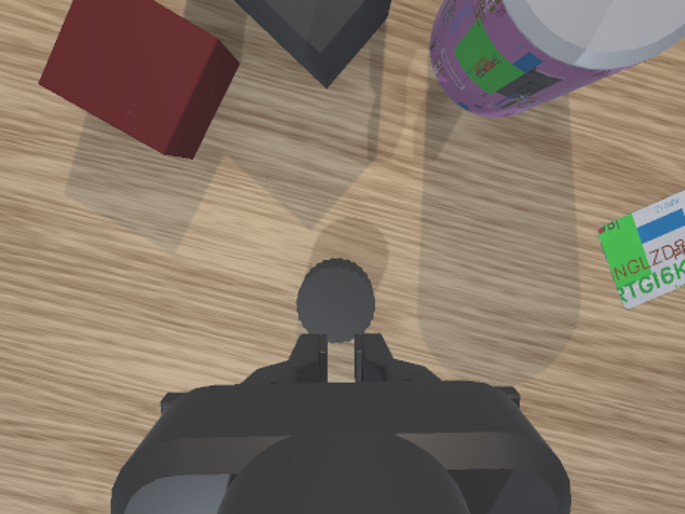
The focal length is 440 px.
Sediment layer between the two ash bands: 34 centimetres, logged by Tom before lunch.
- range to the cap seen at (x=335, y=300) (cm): 23
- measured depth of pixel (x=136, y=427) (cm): 28
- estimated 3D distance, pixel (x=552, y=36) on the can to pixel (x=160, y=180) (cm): 21
